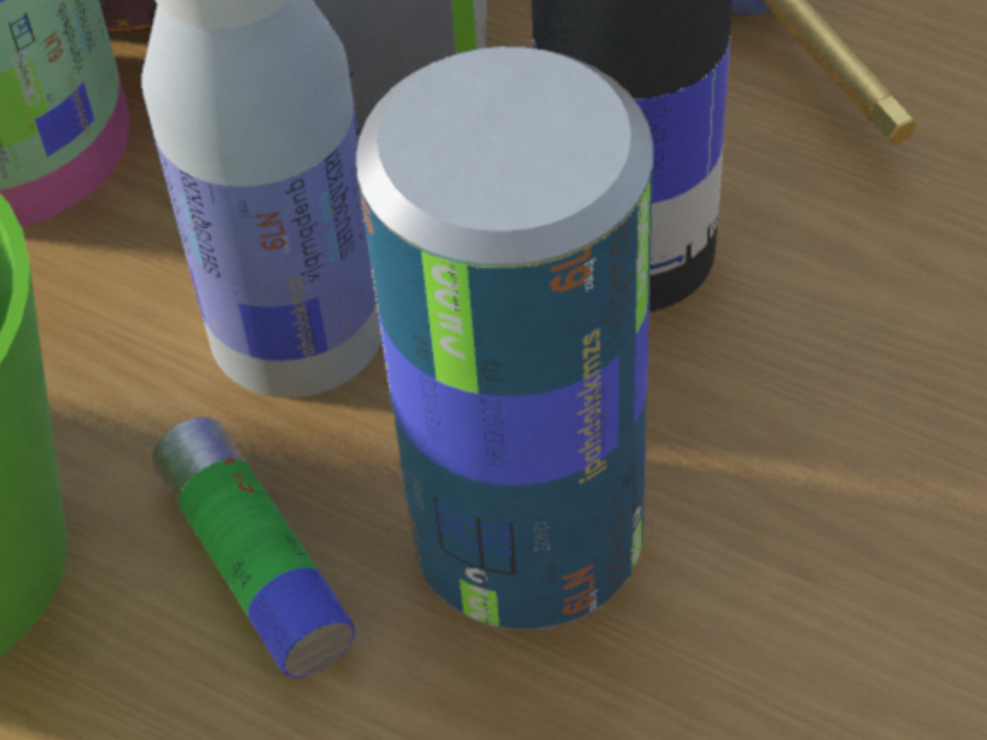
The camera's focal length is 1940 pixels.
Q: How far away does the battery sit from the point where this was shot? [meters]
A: 0.426 m.
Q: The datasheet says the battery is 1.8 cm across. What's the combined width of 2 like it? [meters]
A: 0.036 m.
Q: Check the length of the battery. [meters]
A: 0.069 m.
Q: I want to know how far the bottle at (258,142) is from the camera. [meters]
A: 0.412 m.
